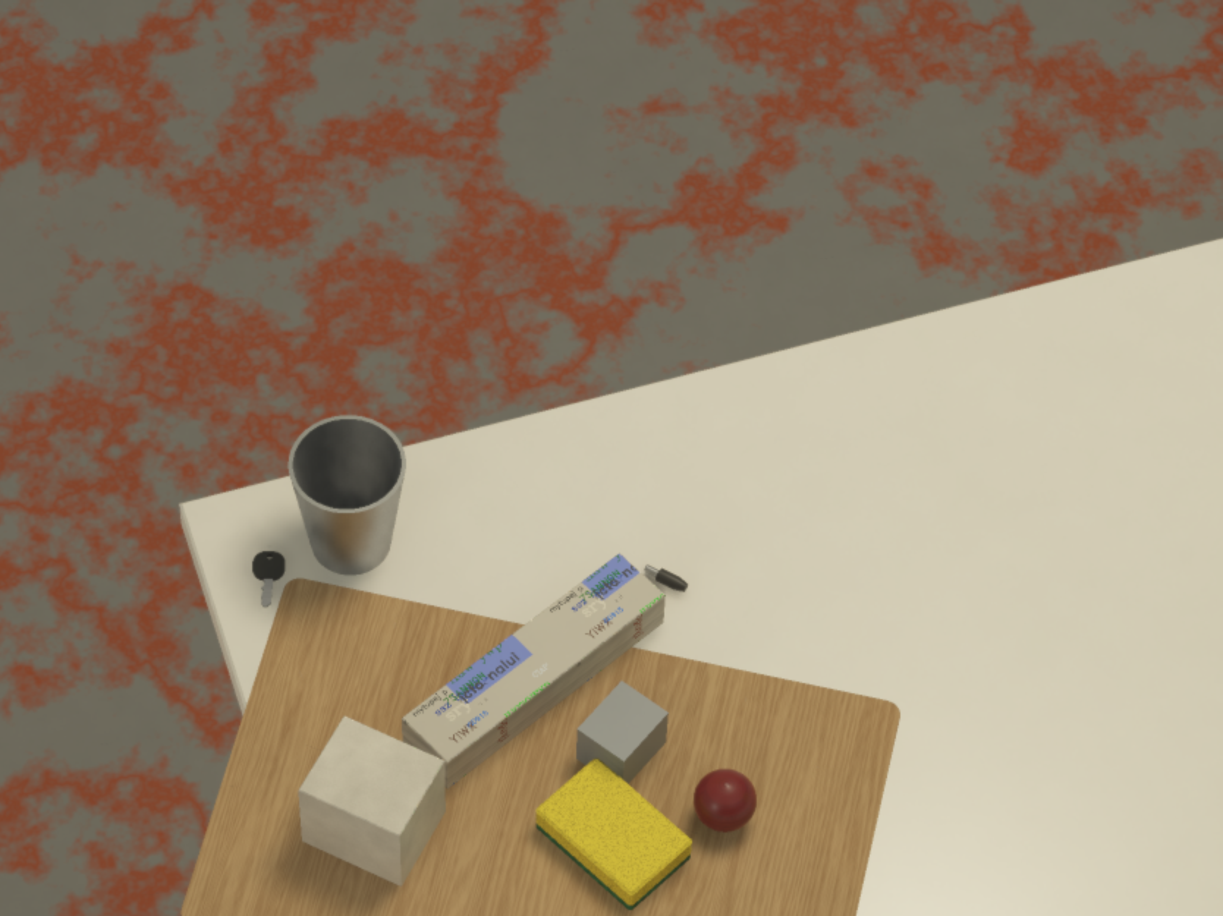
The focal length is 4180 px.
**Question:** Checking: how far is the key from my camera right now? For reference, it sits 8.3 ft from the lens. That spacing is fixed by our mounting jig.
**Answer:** 8.3 ft

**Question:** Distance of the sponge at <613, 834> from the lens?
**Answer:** 7.9 ft

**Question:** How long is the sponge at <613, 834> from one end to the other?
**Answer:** 0.3 ft

